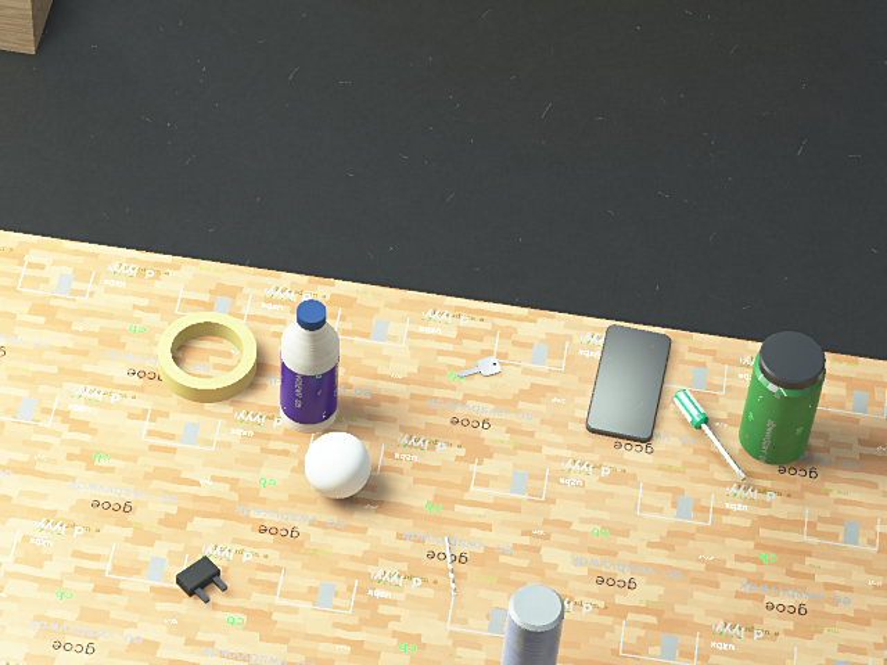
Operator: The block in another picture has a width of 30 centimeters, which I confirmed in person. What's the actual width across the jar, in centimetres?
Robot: 7 centimeters
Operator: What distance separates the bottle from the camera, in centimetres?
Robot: 290 centimeters
